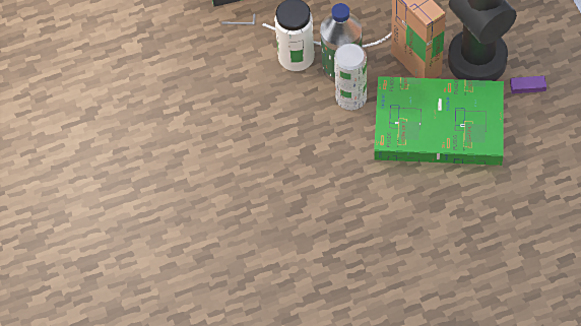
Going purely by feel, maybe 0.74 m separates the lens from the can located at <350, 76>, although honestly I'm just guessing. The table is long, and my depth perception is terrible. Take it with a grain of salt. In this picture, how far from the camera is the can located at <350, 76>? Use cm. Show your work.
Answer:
True size: about 5.1 cm
Opposite edges: (335, 77), (366, 77)
Apparent size = 366 - 335 = 31 px
Focal length: about 1570 px
Distance from the camera = focal length * true size / apparent size = 1570 * 5.1 / 31 = 258.3 cm
